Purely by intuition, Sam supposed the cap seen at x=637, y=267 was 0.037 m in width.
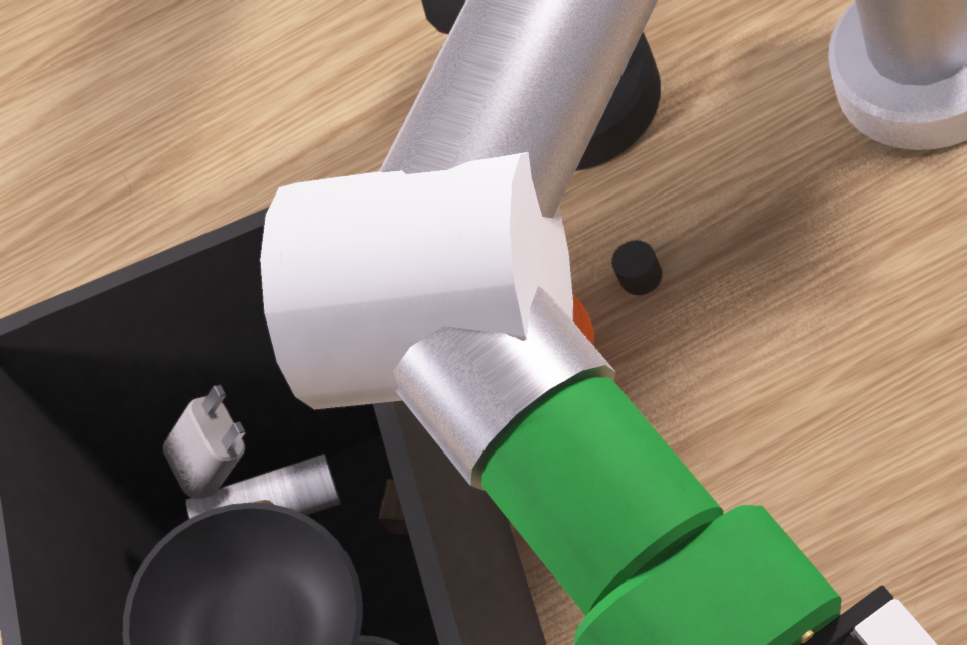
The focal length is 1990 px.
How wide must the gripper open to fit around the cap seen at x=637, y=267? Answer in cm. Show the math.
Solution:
Depth ~ 112.2 cm
Endpoints: (617, 277), (656, 258)
Size in the image = sqrt((656 - 617)**2 + (277 - 258)**2) = 43 px
Actual size = depth * size in the image / focal length = 112.2 * 43 / 1990 = 2.4 cm
